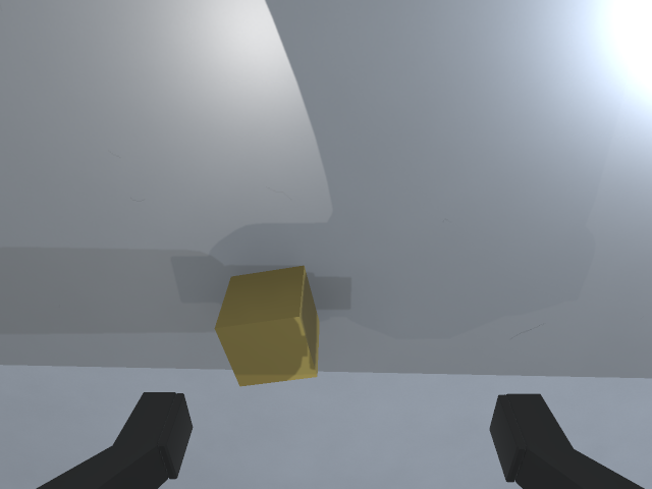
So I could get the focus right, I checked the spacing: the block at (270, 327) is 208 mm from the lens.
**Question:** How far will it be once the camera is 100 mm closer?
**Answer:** 108 mm

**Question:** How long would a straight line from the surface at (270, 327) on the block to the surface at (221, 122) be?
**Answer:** 92 mm

